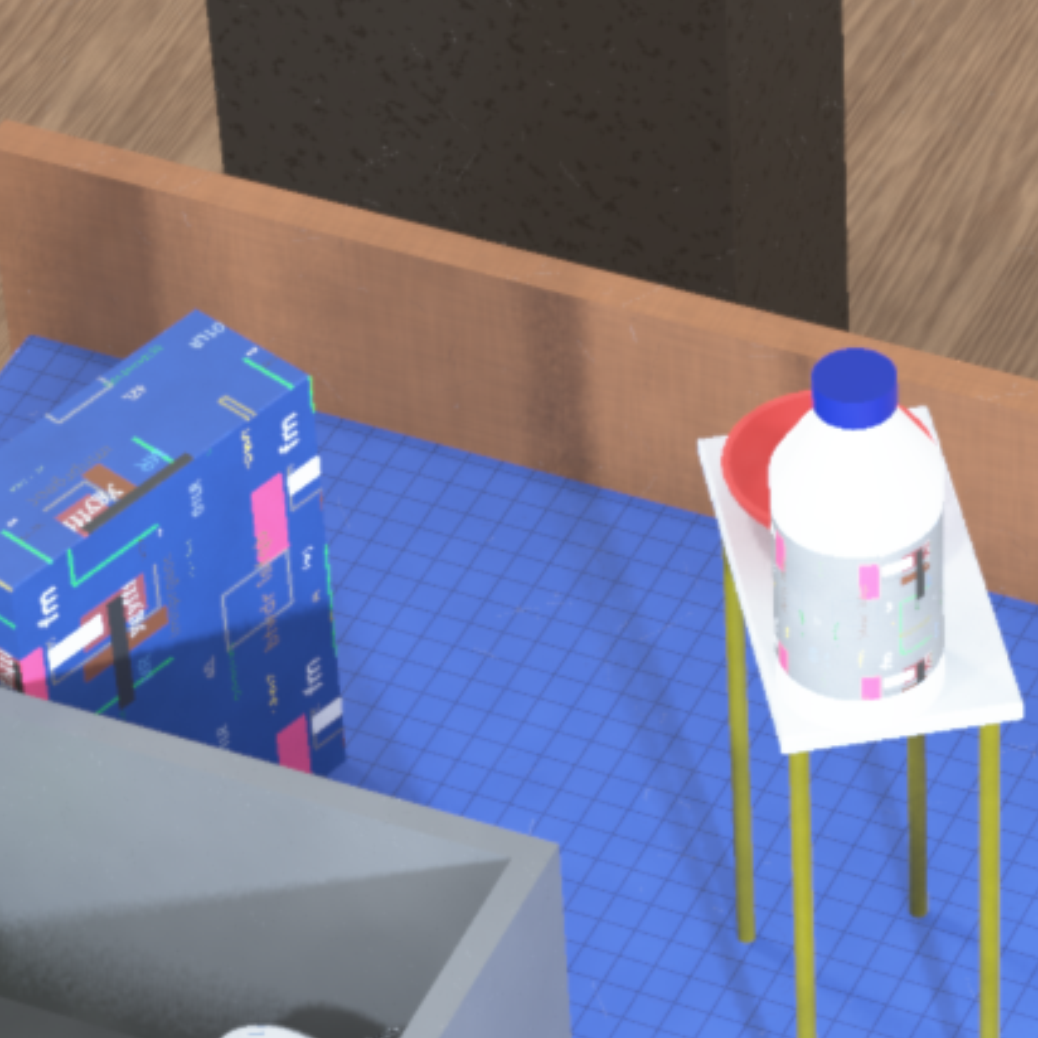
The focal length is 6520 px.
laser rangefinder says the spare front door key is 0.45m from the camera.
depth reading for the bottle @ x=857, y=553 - 2.3m
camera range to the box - 2.59m
